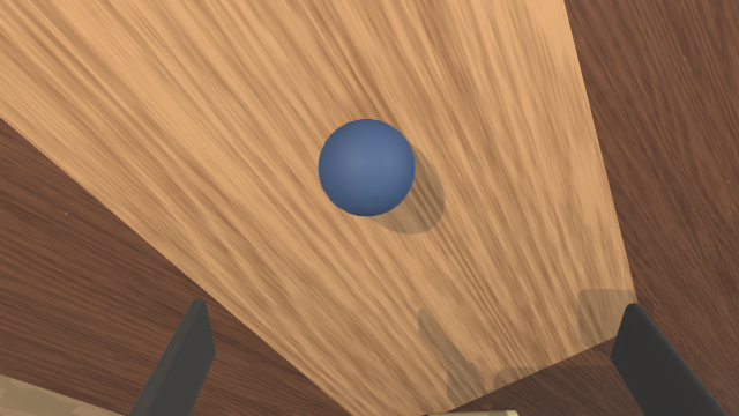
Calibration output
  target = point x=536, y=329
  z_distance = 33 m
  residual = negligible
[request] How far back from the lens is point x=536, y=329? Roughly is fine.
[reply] About 33cm, going by the photo. Is 33 m a typo?
